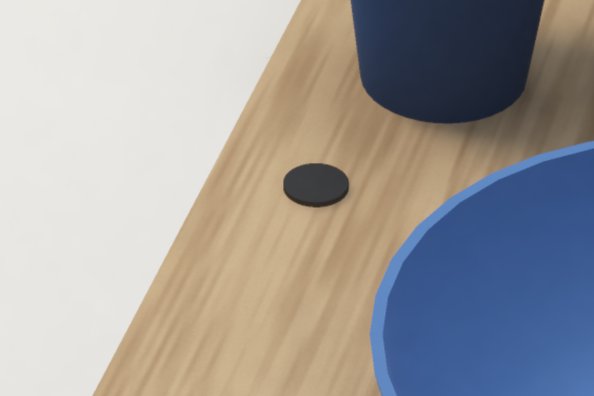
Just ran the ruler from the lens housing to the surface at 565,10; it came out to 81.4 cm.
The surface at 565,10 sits 81.4 cm from the camera.
